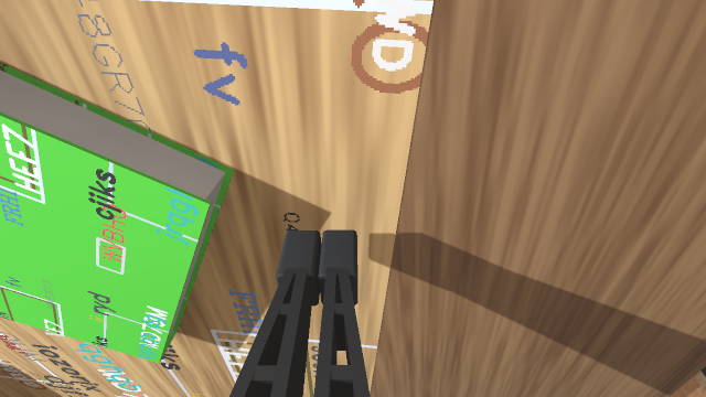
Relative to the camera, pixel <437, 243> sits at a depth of 11.1 cm.
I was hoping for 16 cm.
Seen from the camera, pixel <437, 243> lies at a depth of 11.1 cm.
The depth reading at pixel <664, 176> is 8.7 cm.
